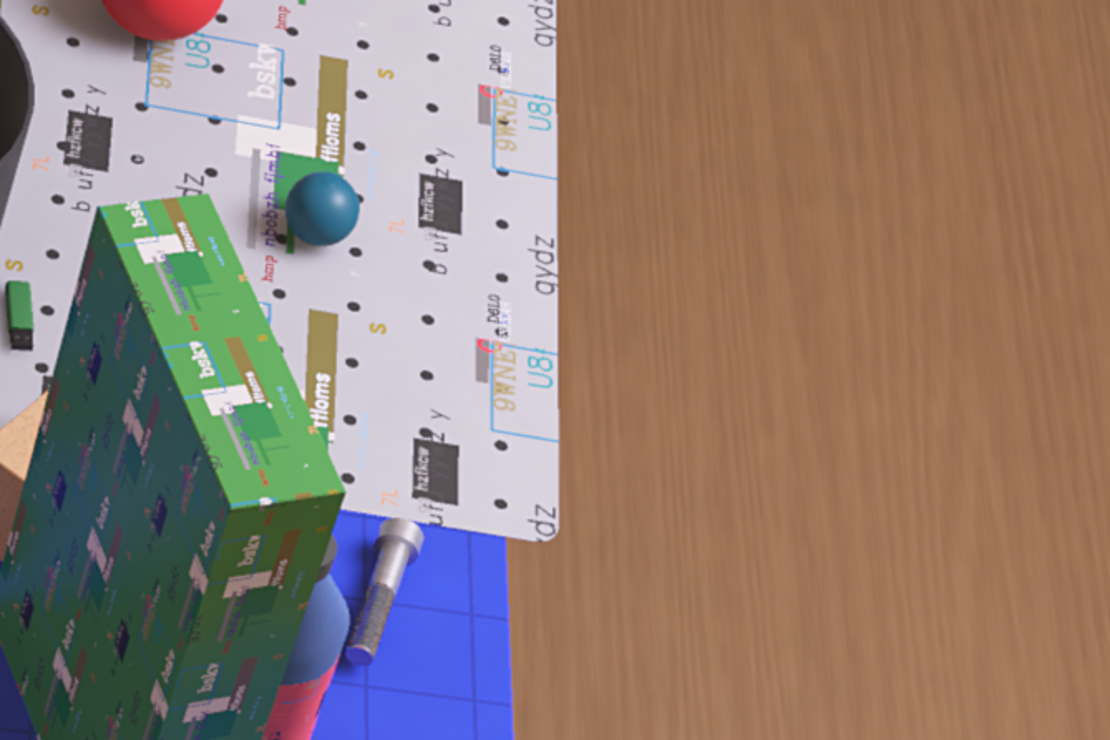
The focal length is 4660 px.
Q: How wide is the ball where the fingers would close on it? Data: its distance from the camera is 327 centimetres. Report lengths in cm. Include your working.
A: Depth = 327.0 cm (given)
Endpoints: (286, 209), (359, 209)
Size in pixels = 359 - 286 = 73 px
Actual size = depth × size in pixels / focal length = 327.0 × 73 / 4660 = 5.1 cm
